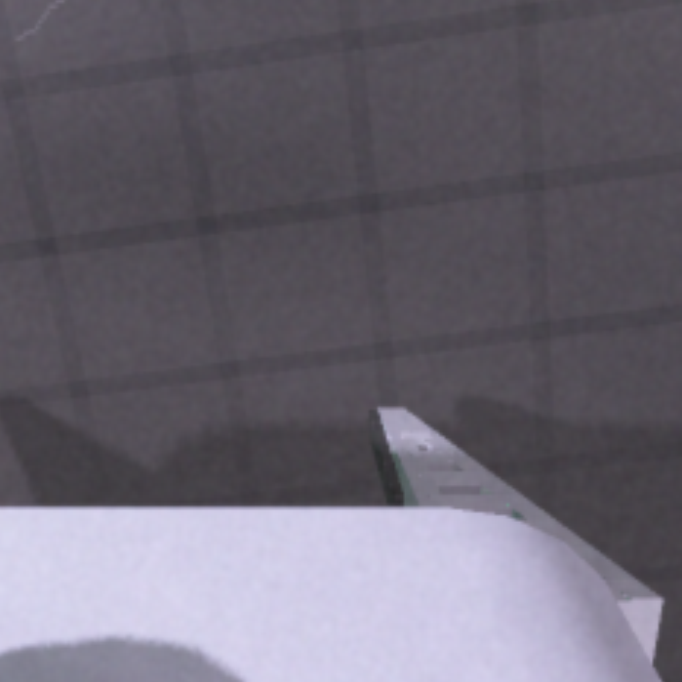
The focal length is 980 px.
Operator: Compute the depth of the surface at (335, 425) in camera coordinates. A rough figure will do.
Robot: Somewhere near 8 in.
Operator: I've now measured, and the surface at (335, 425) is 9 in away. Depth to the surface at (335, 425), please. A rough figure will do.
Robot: That's 9 in.
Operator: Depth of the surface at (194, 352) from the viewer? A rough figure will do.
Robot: The depth is 9 in.
